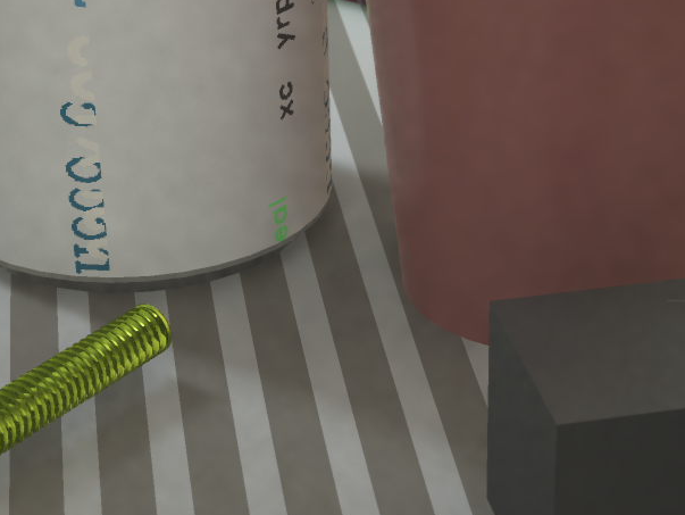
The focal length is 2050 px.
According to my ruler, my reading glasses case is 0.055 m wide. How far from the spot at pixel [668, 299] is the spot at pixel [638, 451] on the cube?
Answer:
About 0.029 m
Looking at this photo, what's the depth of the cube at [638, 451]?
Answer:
About 0.24 m
